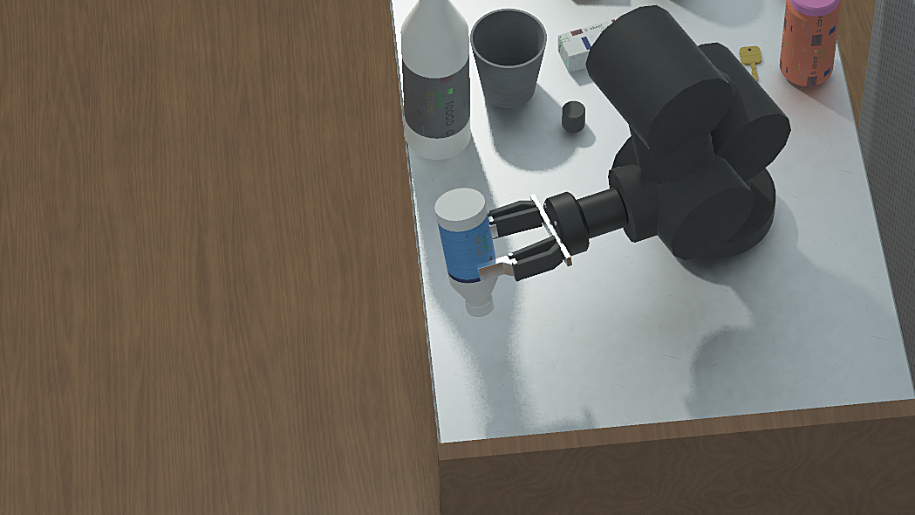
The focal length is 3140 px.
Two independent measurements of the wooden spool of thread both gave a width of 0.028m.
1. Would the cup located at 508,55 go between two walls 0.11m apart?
yep
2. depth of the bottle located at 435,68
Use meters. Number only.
3.48
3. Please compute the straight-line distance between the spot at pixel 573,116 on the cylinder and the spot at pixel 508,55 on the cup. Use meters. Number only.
0.12
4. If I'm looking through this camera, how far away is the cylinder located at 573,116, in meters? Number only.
3.62
